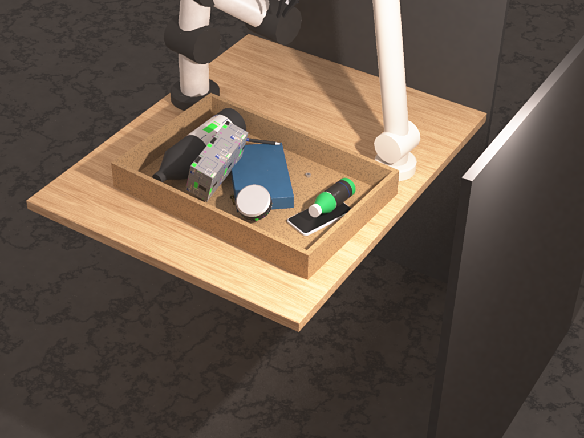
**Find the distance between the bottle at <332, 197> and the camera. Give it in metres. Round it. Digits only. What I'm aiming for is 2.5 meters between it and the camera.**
2.7

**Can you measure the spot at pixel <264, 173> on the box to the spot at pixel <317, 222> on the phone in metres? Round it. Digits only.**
0.2

